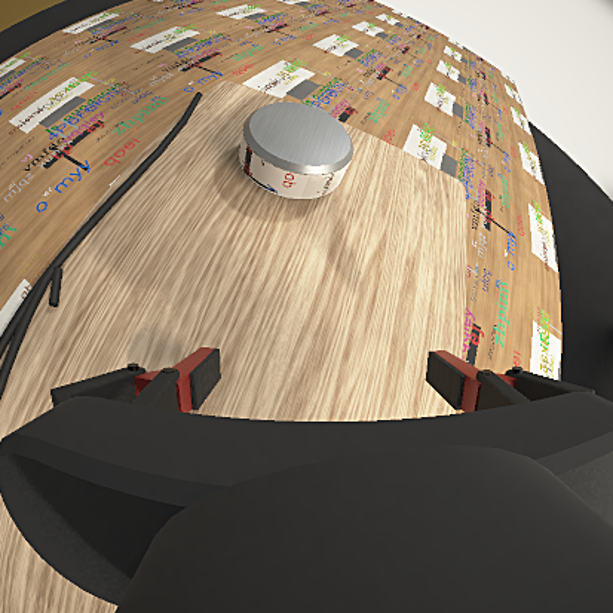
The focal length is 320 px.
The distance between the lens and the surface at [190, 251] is 190 mm.
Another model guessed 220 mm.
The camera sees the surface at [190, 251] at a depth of 190 mm.
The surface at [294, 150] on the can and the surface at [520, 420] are 202 mm apart.
